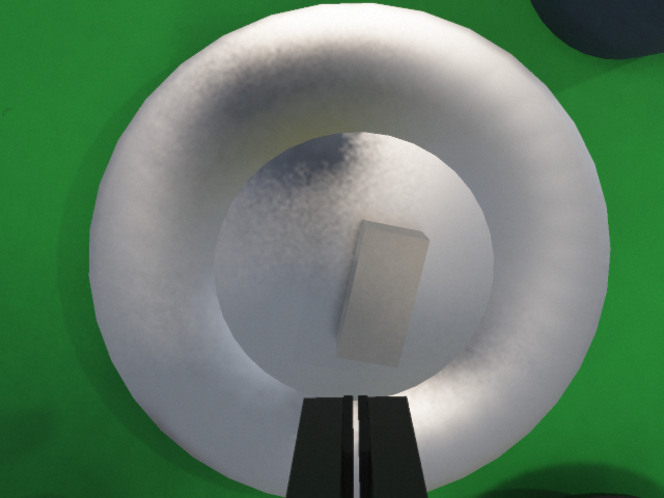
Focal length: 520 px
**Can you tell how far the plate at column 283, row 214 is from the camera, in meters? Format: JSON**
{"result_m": 0.199}

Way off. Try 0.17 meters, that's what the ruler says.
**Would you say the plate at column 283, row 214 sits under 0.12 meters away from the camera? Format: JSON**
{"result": false}

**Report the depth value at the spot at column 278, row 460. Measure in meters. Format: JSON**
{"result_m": 0.184}

